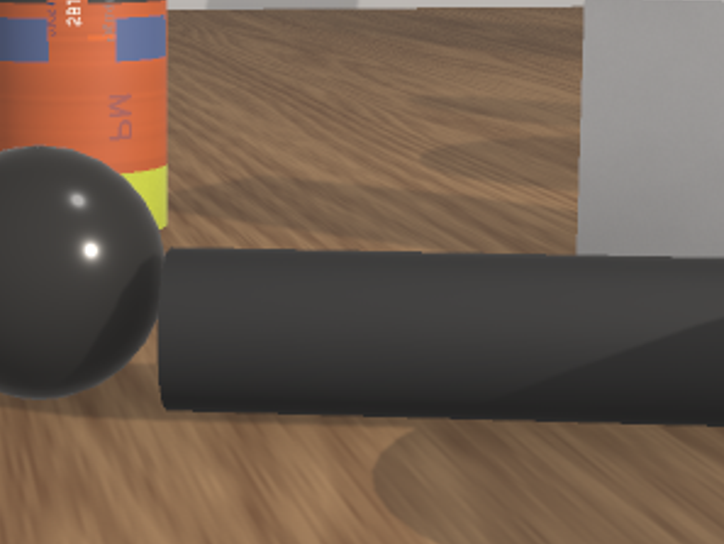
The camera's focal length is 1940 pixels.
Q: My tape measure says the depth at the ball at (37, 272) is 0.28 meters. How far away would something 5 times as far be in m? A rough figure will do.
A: 1.4 meters
